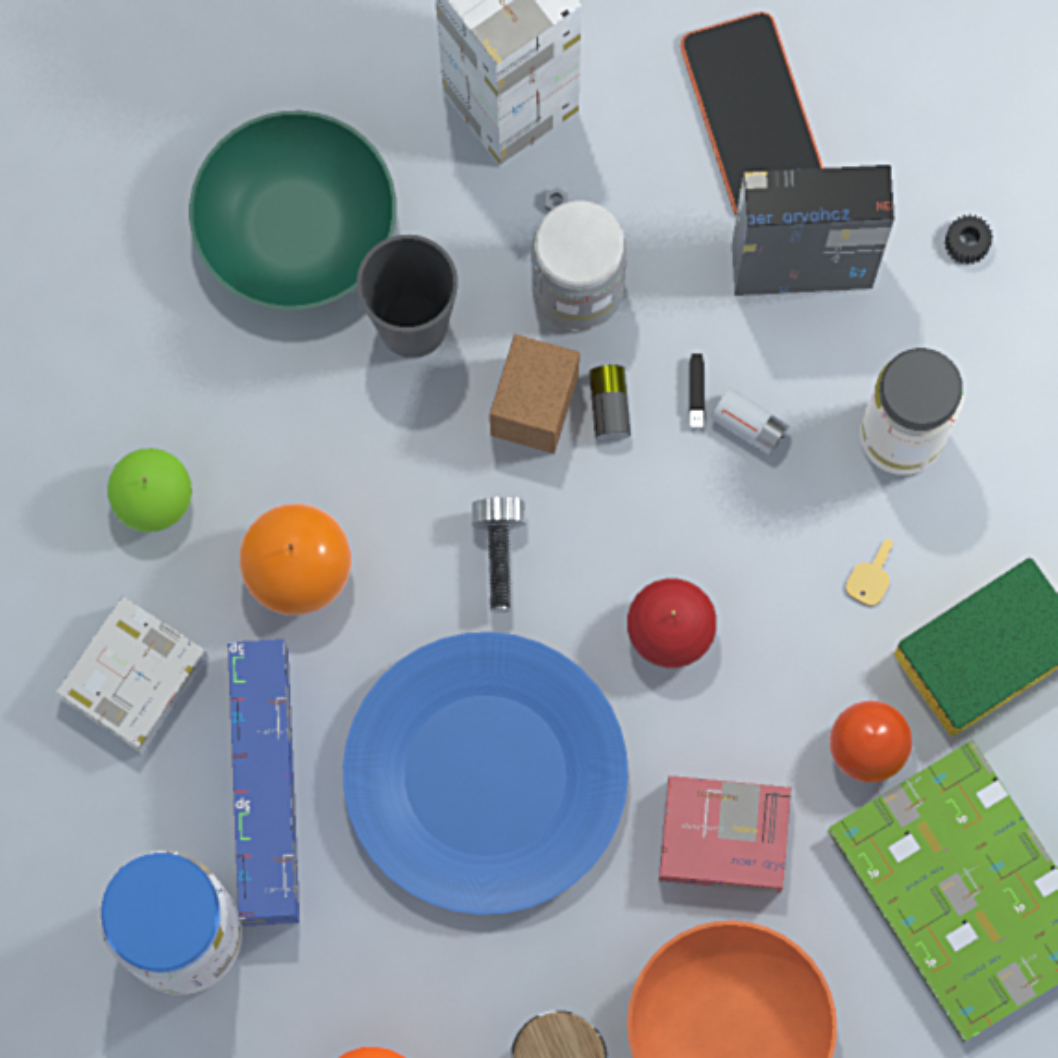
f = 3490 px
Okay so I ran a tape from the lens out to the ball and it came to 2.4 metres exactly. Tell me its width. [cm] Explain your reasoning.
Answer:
Depth: about 240.0 cm (as stated)
Edge pixels: (829, 741), (910, 741)
Span in the image = 910 - 829 = 81 px
Physical span = depth * span in the image / focal length = 240.0 * 81 / 3490 = 5.6 cm
